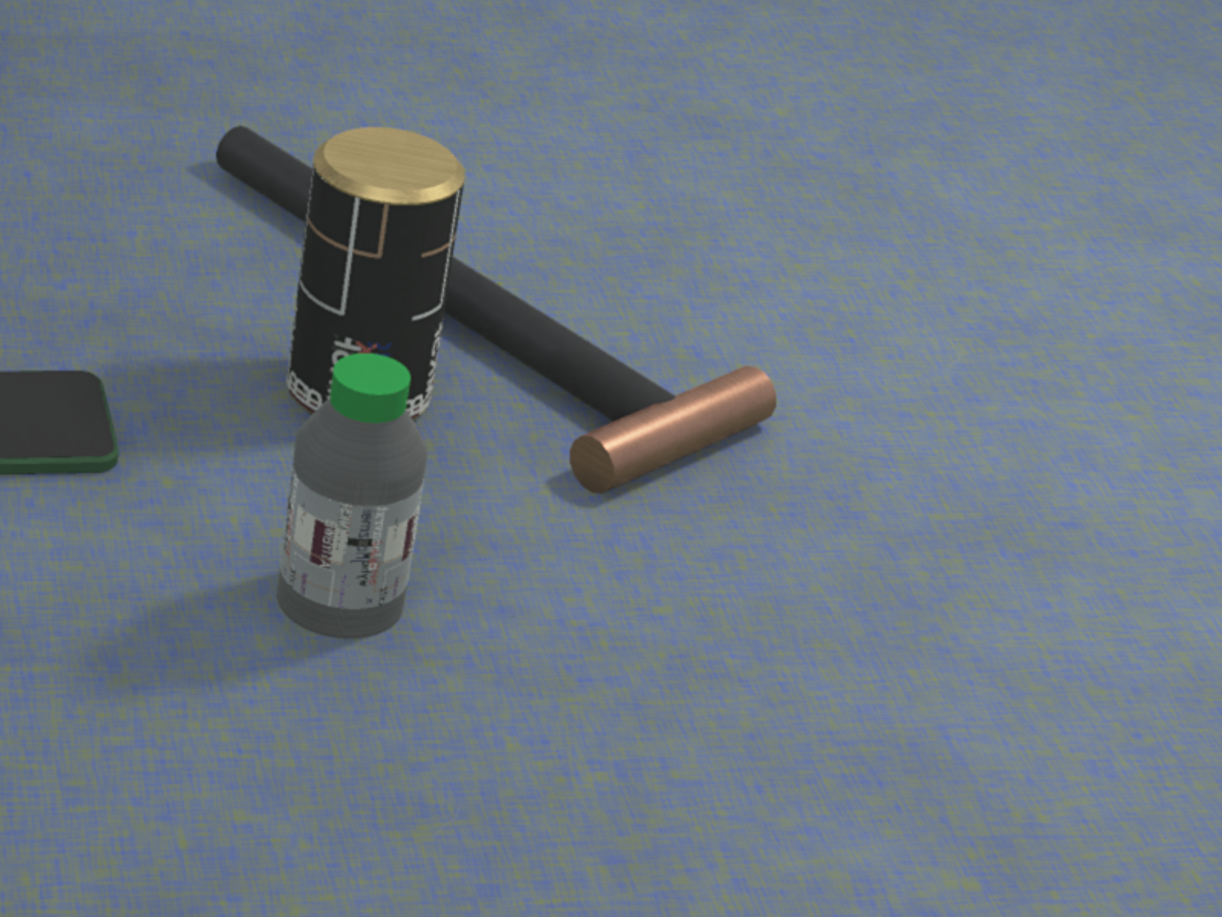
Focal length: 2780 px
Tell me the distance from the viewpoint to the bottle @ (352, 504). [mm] Maybe 1077 millimetres.
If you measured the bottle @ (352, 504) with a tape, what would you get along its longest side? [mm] That's around 117 millimetres.
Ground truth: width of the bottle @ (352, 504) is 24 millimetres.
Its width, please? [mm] That's given as 24 millimetres.
